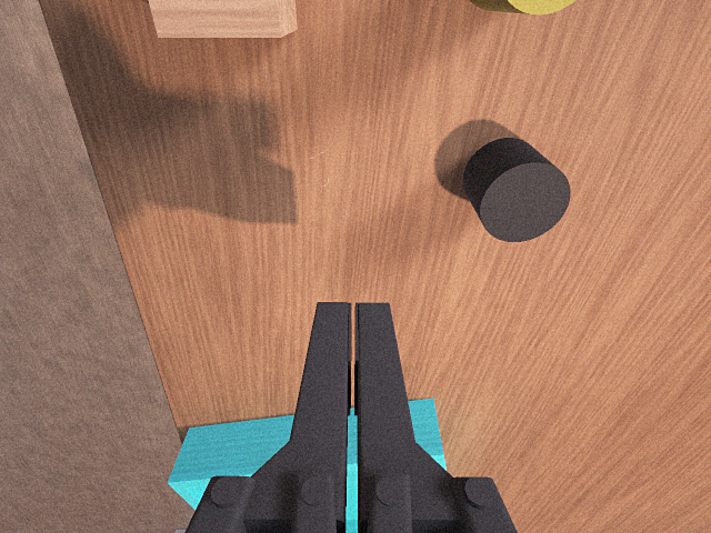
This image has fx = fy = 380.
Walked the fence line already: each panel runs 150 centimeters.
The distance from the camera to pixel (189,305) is 20 centimeters.
